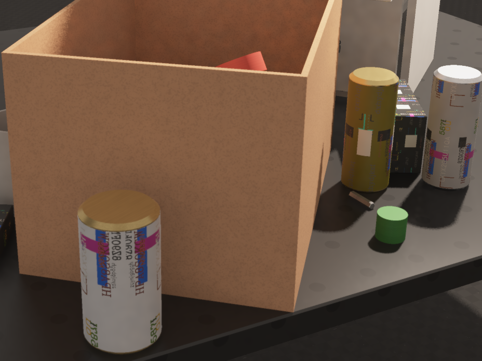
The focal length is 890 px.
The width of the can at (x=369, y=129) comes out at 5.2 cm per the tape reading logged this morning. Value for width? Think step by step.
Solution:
Physical size = 5.2 cm (given)
Answer: 5.2 cm
